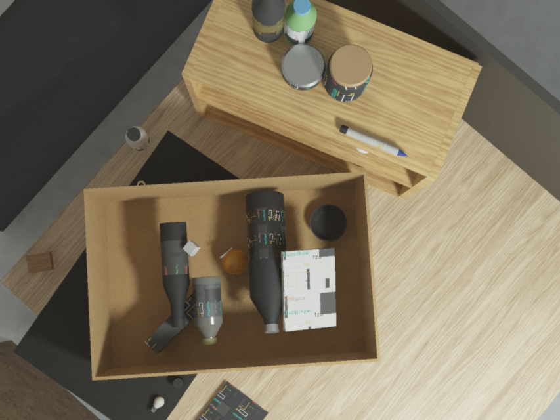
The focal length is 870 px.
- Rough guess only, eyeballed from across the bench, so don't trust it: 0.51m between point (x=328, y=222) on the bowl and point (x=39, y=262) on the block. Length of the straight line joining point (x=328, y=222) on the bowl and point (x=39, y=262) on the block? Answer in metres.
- ~0.68m
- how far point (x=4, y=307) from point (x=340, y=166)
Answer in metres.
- ~1.26m
